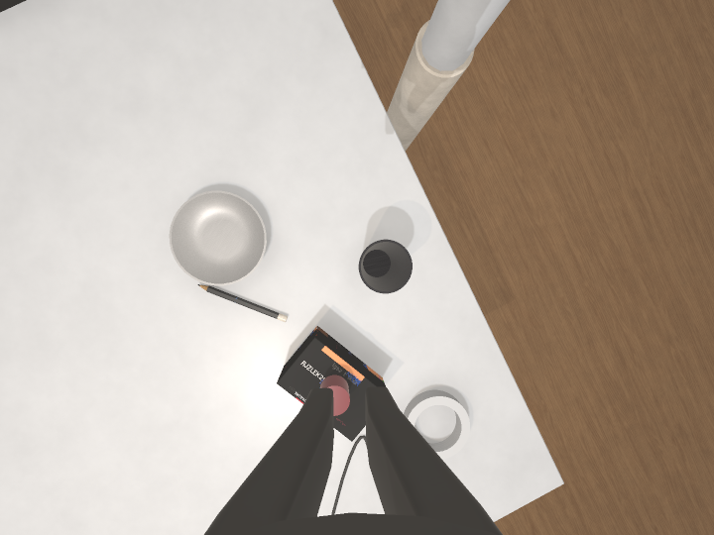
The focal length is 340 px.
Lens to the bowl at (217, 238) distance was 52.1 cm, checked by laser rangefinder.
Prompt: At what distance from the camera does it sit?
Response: 52.1 cm.

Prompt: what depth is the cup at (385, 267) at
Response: 54.1 cm.

